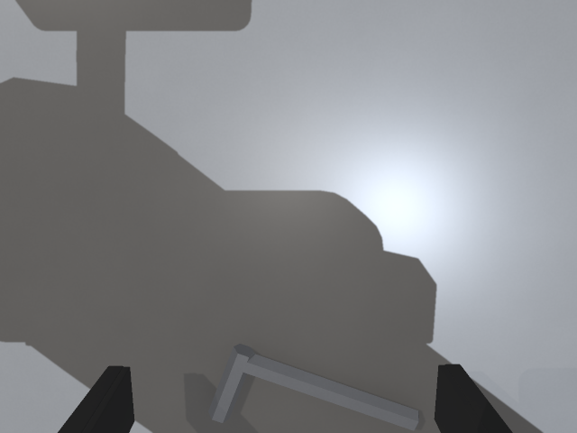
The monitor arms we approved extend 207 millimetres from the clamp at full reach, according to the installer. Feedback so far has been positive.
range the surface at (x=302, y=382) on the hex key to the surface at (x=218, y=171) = 87 millimetres.
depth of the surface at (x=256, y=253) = 176 millimetres.
